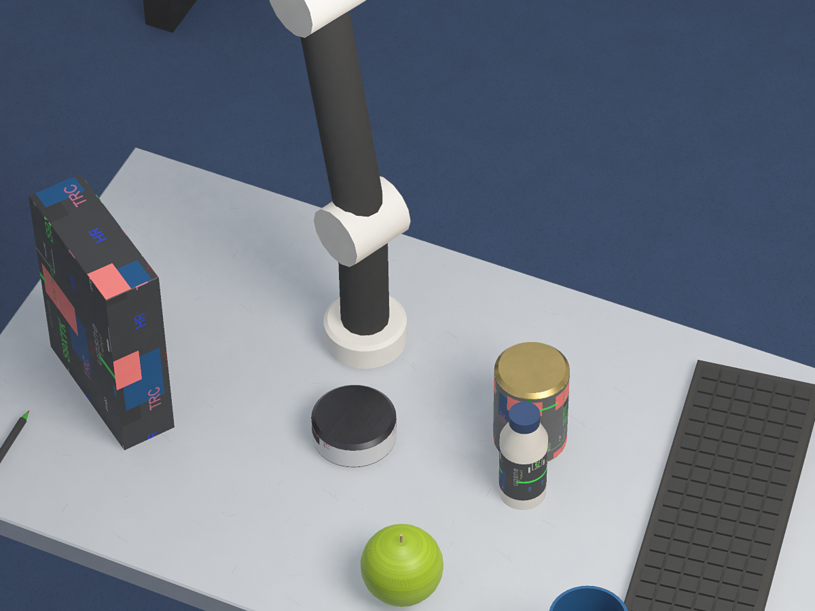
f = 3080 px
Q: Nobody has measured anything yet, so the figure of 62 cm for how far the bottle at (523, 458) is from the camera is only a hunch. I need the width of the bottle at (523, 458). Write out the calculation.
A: Distance: about 297.5 cm
Opposite edges: (499, 455), (546, 456)
Apparent span = sqrt((546 - 499)^2 + (456 - 455)^2) = 47 px
Physical span = distance * apparent span / focal length = 297.5 * 47 / 3080 = 4.5 cm
